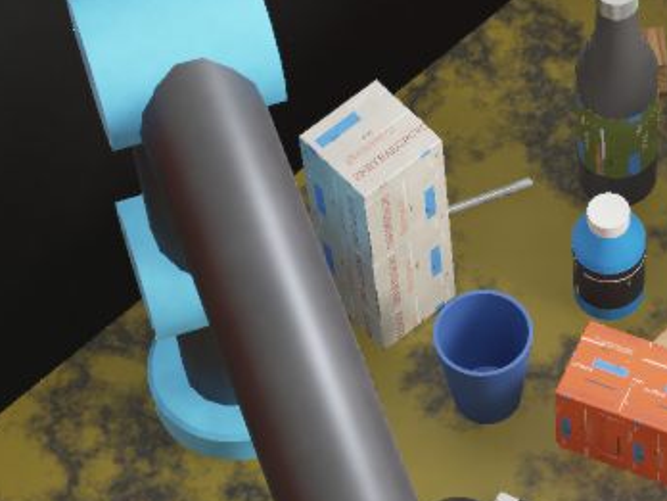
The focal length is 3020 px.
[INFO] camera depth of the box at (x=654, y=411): 2.09 metres
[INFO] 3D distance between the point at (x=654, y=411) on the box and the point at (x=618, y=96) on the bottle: 0.23 metres
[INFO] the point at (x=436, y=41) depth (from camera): 2.66 metres
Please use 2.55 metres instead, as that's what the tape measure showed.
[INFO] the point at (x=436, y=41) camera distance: 2.55 metres
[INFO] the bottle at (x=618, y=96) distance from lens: 2.07 metres
